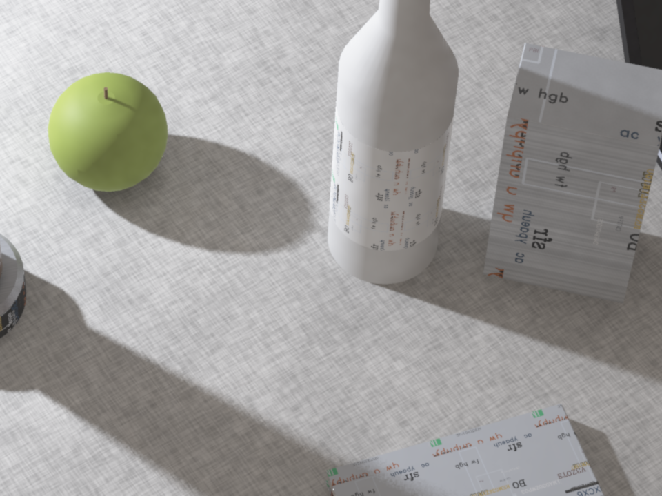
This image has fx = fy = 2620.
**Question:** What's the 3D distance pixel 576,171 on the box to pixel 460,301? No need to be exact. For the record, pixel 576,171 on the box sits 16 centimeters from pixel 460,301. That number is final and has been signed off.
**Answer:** 16 centimeters.

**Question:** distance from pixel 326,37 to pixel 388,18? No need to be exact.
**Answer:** Approximately 34 centimeters.

